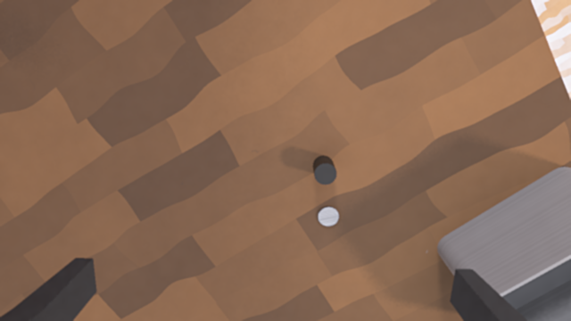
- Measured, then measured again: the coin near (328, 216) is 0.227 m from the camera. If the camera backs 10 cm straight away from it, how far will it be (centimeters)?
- 32.7 cm.
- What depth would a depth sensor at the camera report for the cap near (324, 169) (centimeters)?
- 20.2 cm.
